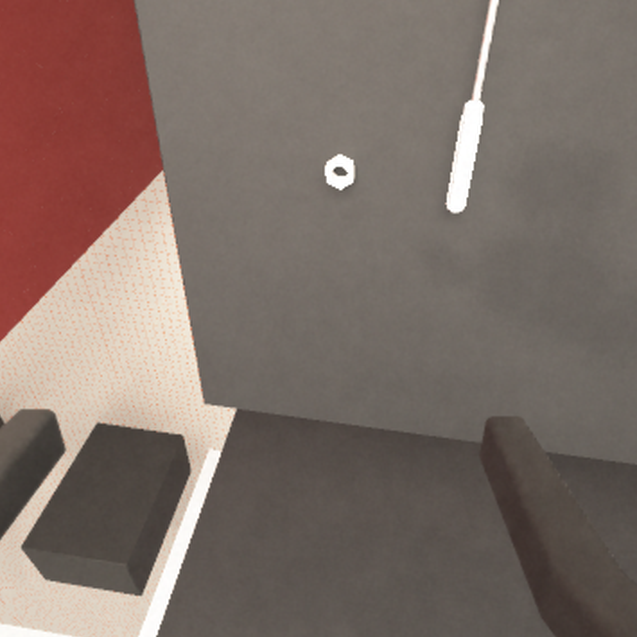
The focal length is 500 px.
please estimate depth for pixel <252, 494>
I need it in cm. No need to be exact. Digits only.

66

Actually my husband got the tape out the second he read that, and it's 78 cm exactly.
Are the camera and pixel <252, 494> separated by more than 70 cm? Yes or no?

yes

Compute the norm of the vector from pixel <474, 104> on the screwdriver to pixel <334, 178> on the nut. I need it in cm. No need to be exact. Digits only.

12

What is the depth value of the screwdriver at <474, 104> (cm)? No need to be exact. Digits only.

37

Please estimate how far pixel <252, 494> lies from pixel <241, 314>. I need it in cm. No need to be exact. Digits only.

36

